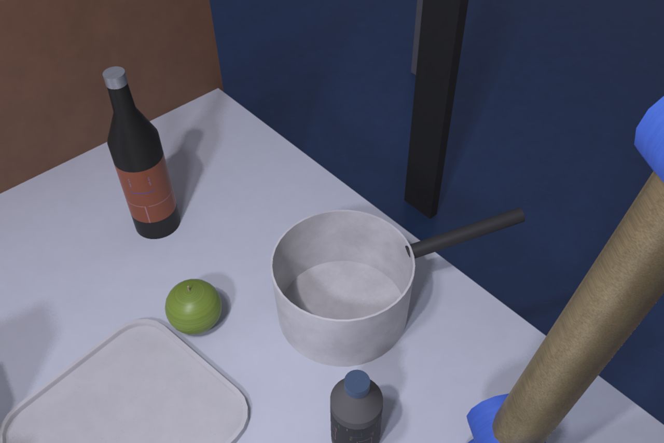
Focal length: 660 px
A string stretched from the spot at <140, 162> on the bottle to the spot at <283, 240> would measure 24 cm.
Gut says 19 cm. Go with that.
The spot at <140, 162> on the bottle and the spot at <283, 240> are 24 cm apart.
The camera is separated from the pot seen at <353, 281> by 103 cm.
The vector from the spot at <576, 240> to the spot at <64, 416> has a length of 183 cm.
